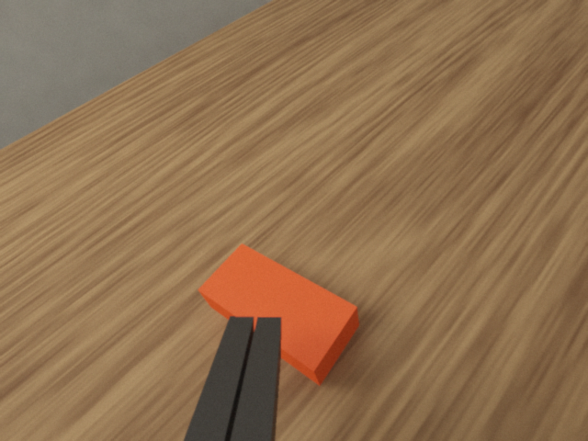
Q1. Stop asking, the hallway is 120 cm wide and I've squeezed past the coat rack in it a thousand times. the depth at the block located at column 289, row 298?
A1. around 12.9 cm

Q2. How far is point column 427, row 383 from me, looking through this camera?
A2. around 11.6 cm

